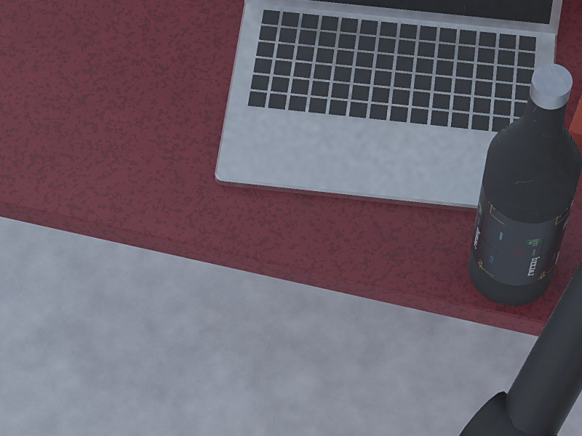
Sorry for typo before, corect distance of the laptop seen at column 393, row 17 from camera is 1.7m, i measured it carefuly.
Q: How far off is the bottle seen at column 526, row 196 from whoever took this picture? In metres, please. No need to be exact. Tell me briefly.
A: Depth: 1.4m.
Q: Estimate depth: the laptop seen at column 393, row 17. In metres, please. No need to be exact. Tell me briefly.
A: According to the information above, 1.7m.
